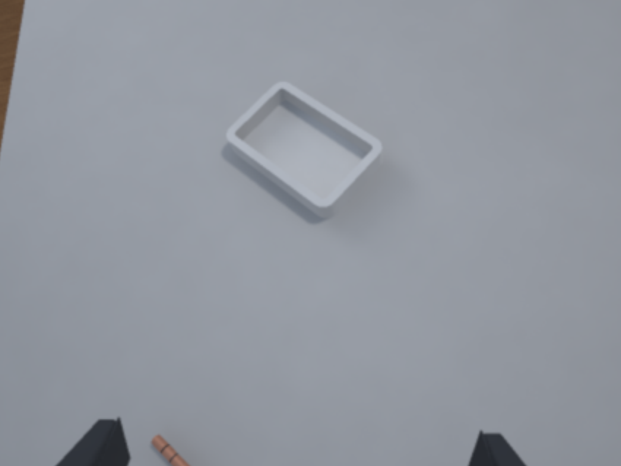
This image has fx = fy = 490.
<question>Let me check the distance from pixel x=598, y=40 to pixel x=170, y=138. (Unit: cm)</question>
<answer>31.6</answer>
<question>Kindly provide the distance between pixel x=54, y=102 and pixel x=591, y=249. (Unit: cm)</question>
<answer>41.4</answer>
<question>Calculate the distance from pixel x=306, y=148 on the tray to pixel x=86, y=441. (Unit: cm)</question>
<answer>25.9</answer>
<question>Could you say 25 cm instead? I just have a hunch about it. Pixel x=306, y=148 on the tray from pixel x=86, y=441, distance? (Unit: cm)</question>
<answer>25.9</answer>
